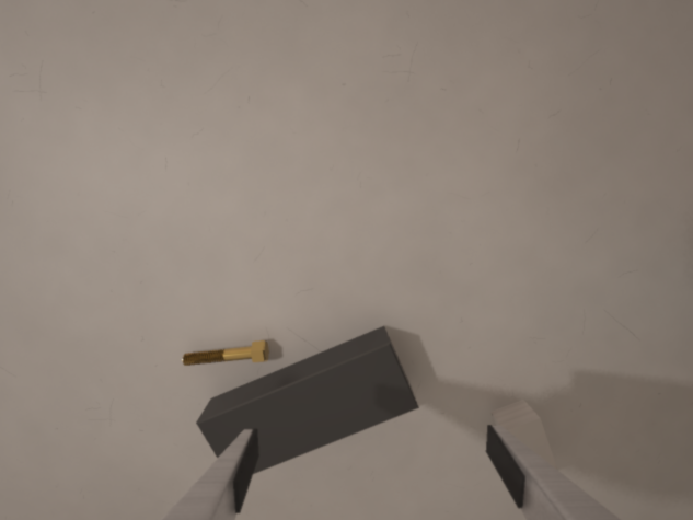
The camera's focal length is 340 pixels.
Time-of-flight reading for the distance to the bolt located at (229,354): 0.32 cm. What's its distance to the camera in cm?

That 0.32 cm doesn't fit this picture. I'd estimate 20.6 cm.

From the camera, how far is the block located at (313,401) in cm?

~19.5 cm

